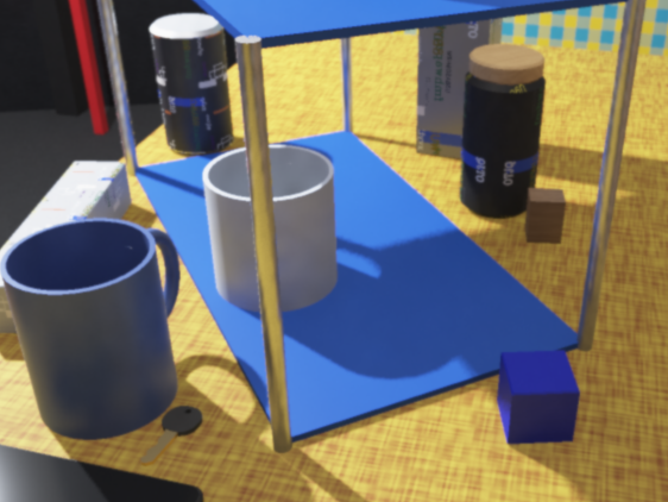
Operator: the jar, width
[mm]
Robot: 65 mm
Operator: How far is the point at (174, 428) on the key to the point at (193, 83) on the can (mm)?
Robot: 399 mm
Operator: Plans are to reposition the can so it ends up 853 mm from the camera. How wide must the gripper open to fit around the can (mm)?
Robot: 64 mm
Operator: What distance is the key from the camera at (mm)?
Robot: 506 mm
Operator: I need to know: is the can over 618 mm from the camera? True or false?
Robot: true
